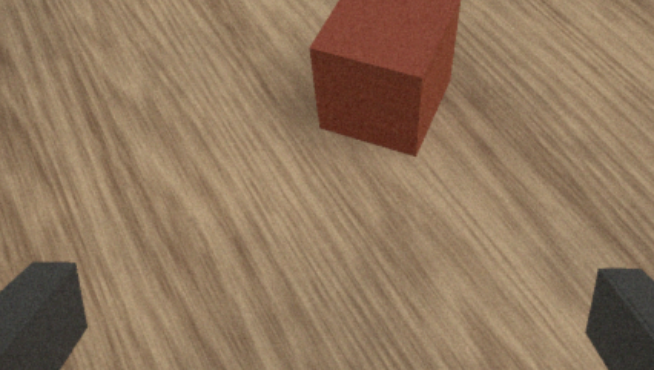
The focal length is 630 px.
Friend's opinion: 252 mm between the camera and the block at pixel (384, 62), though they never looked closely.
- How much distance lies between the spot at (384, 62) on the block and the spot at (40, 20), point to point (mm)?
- 158 mm
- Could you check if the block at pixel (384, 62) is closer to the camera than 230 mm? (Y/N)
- Y
